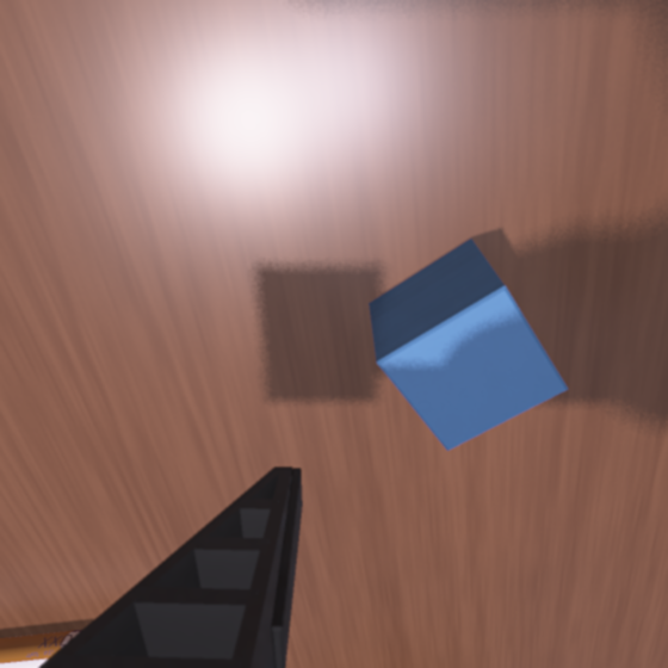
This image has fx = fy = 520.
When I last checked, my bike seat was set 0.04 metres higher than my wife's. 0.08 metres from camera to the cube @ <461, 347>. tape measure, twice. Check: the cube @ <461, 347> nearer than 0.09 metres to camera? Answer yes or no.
yes

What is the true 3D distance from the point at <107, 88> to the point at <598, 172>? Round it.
approx. 0.08 metres

